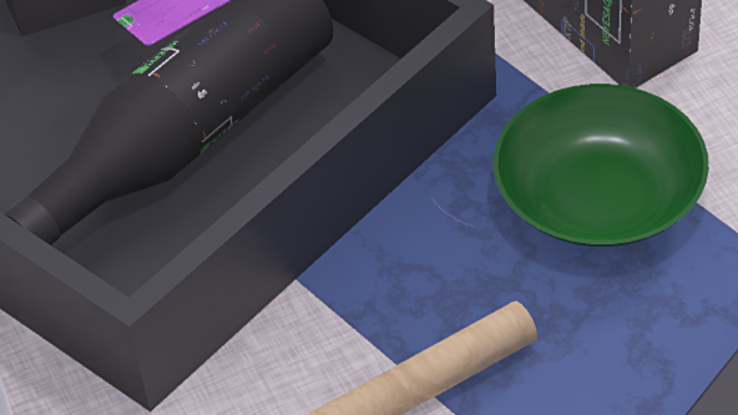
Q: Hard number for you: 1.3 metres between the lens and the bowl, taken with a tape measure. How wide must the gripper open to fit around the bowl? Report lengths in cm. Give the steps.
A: Depth ~ 130.0 cm (your figure)
Edge pixels: (494, 165), (708, 165)
Span in pixels = 708 - 494 = 214 px
Focal length ~ 2270 px
True span = depth * span in pixels / focal length = 130.0 * 214 / 2270 = 12.3 cm
